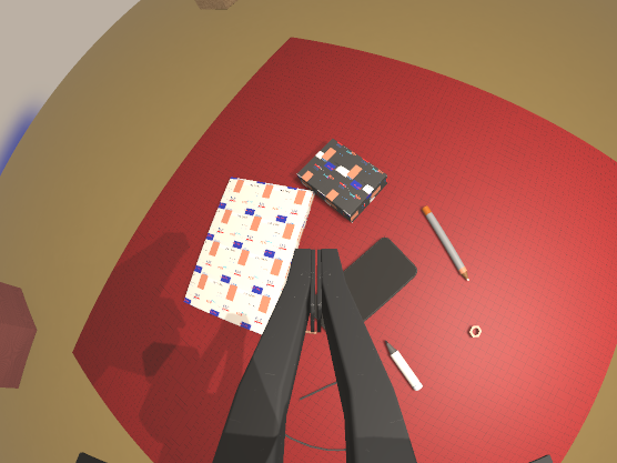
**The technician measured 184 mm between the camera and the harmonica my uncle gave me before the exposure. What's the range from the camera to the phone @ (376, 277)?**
approx. 424 mm

